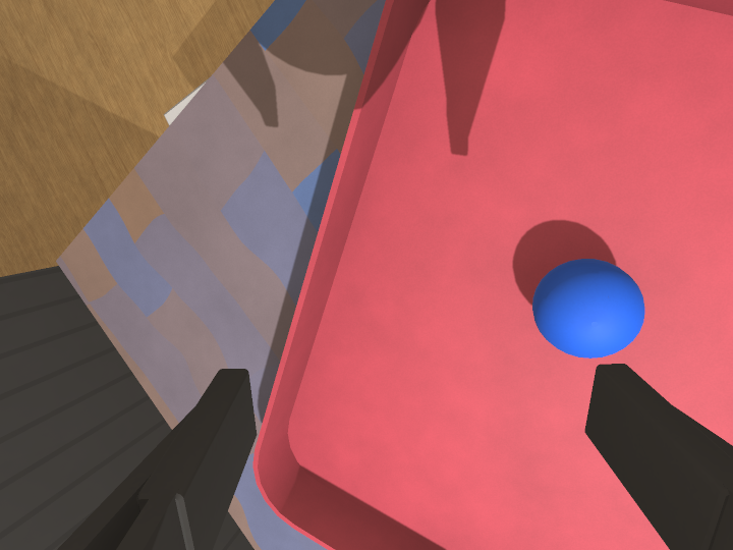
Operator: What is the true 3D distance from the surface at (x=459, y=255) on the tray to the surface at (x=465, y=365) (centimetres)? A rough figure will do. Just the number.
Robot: 6
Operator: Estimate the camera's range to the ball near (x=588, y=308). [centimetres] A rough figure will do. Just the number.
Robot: 16
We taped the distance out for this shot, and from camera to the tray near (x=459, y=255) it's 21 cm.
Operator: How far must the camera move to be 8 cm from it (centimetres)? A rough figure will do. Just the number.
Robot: 13
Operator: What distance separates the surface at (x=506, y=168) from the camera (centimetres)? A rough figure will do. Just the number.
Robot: 19
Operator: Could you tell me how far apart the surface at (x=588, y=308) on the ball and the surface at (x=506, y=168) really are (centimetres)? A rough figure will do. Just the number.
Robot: 8
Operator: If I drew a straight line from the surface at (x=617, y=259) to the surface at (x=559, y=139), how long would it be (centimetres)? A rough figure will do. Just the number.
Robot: 6
